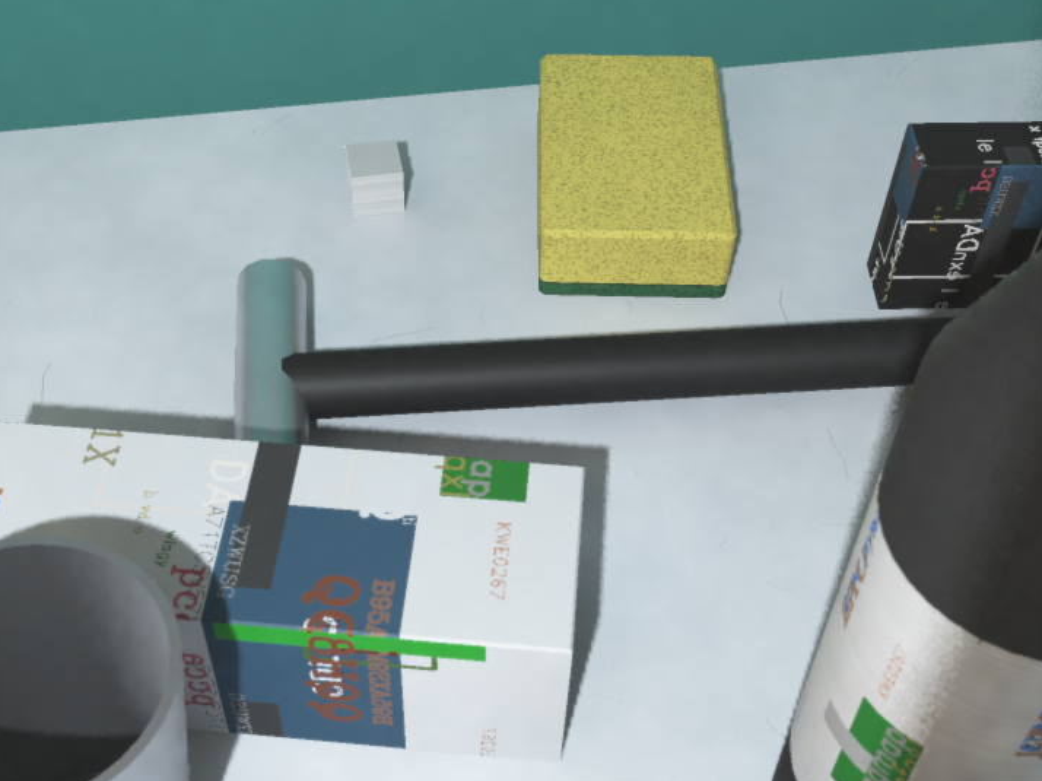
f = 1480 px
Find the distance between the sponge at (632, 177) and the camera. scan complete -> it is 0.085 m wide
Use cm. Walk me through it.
Physical size ≈ 8.5 cm (given)
Endpoints: (539, 175), (728, 175)
Size in pixels = 728 - 539 = 189 px
Distance from the camera = focal length · physical size / size in pixels = 1480 · 8.5 / 189 = 66.6 cm
